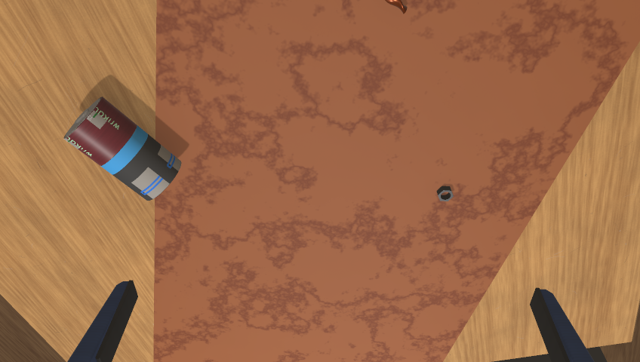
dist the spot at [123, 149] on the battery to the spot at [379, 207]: 17.5 centimetres
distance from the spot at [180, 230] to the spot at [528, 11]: 27.1 centimetres
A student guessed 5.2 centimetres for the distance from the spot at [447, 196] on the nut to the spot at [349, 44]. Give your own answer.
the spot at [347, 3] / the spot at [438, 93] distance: 7.9 centimetres
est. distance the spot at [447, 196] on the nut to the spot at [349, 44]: 13.2 centimetres
